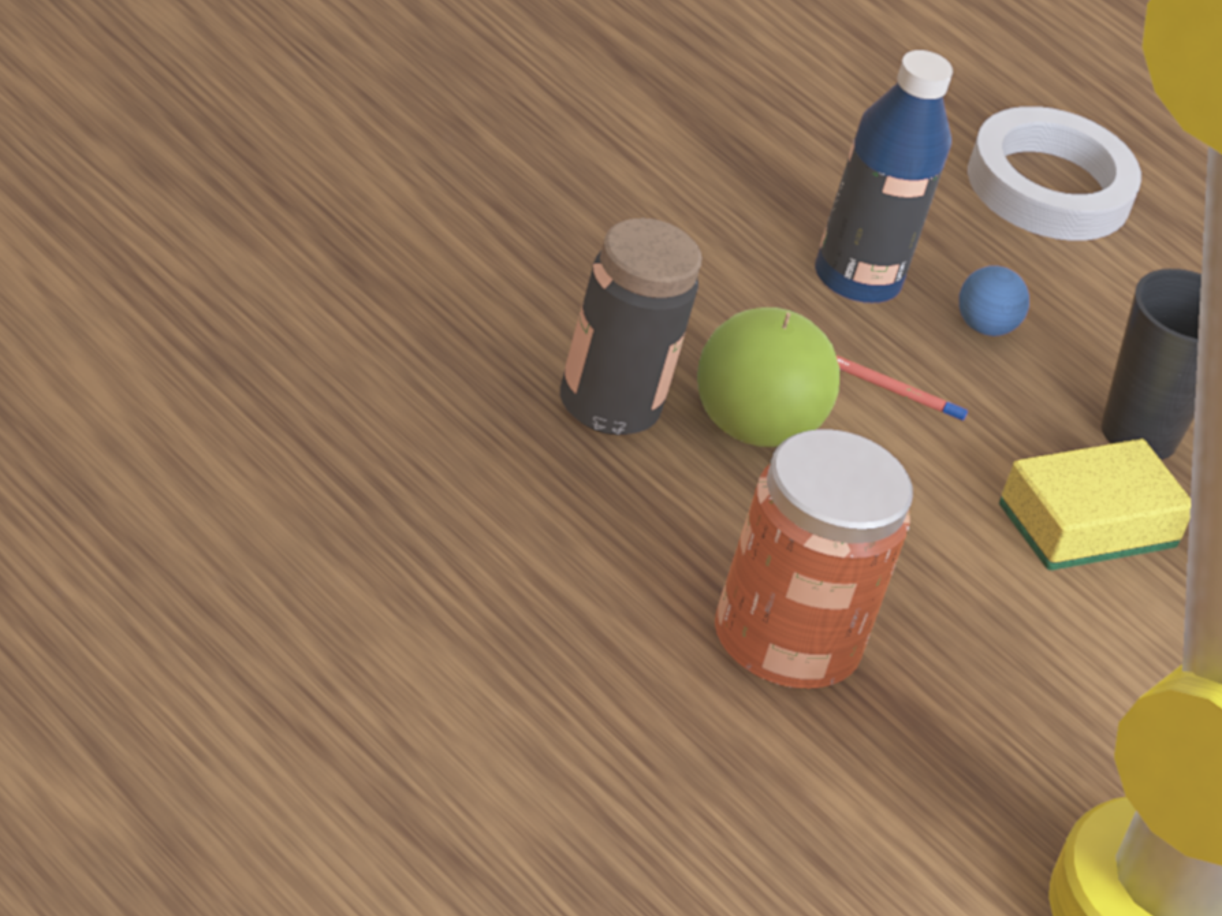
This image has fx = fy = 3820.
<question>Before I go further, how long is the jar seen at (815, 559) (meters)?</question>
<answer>0.14 meters.</answer>
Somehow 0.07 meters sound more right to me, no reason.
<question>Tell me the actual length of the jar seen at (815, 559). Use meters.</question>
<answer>0.14 meters.</answer>
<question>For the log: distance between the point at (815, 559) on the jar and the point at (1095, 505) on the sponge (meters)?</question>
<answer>0.25 meters.</answer>
